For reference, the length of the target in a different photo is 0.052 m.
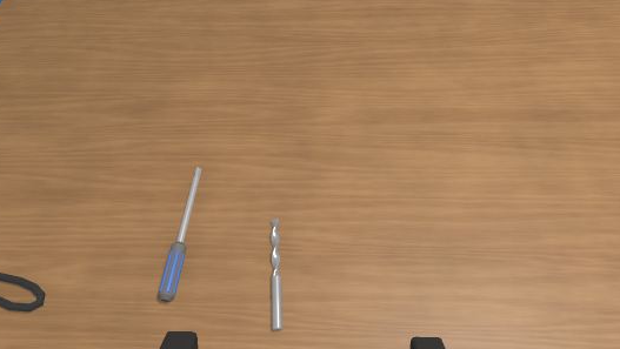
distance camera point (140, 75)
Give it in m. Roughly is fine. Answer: 0.47 m
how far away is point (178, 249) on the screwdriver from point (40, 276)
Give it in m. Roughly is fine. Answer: 0.11 m
